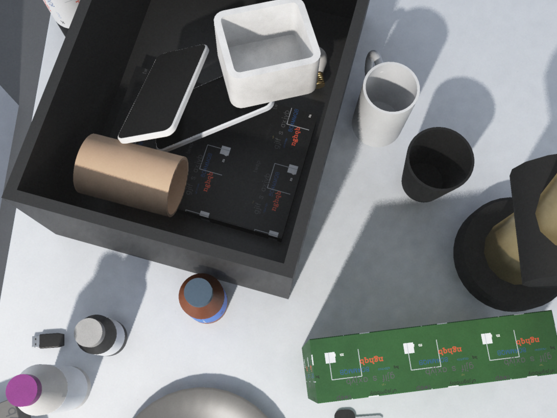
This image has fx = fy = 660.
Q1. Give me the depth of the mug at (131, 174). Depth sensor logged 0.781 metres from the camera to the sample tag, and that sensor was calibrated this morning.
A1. about 0.702 metres

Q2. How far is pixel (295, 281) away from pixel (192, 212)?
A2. about 0.151 metres

